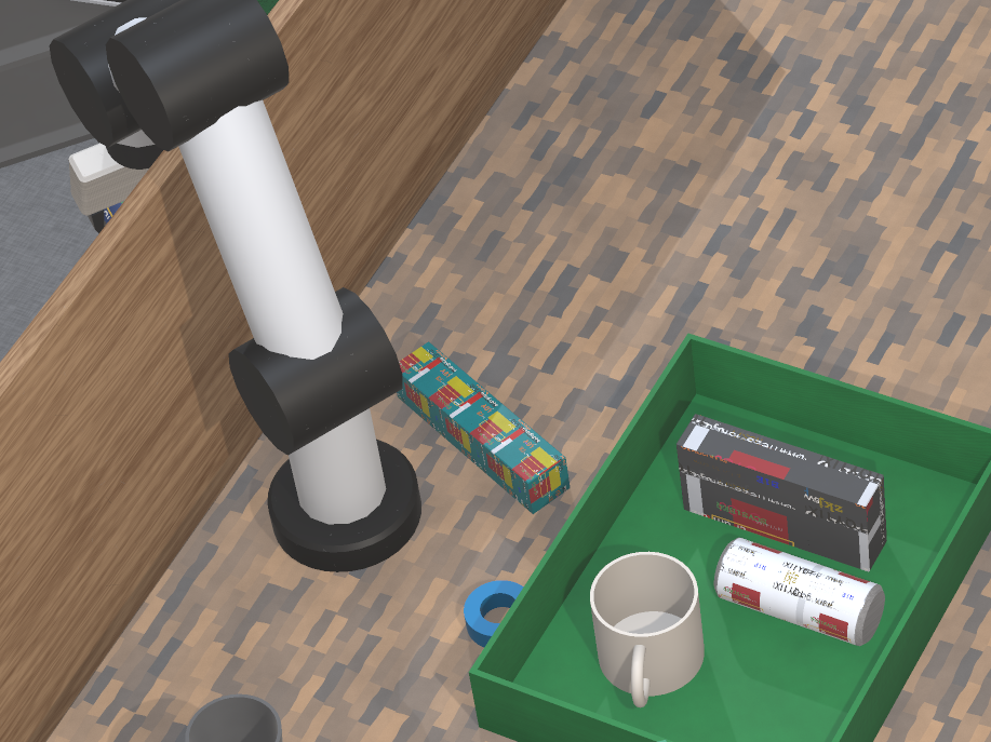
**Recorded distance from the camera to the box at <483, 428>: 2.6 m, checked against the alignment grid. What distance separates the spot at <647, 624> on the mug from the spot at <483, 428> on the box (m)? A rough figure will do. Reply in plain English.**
I get 0.2 m.

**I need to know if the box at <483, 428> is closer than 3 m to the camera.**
yes

